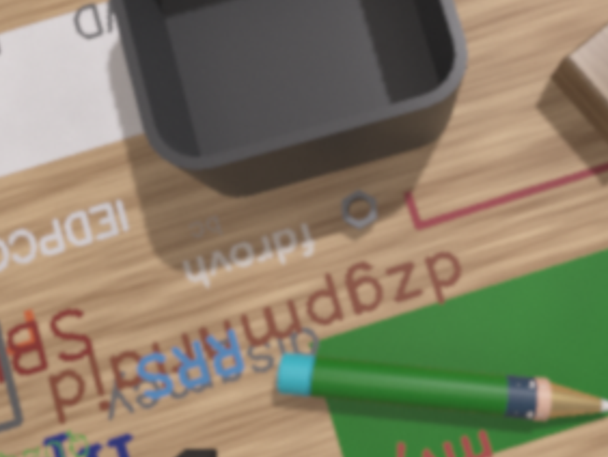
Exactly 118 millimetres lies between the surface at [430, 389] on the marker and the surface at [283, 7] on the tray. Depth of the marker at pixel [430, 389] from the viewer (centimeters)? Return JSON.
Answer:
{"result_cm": 14.3}
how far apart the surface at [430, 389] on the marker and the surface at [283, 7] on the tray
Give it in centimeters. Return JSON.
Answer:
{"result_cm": 11.8}
